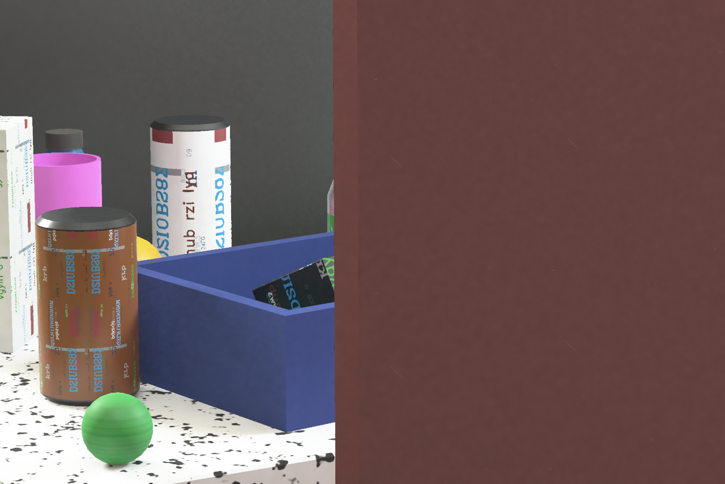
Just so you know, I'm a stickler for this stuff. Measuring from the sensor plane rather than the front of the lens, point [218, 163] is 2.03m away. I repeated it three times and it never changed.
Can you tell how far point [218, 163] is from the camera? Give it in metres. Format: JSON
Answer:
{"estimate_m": 2.03}
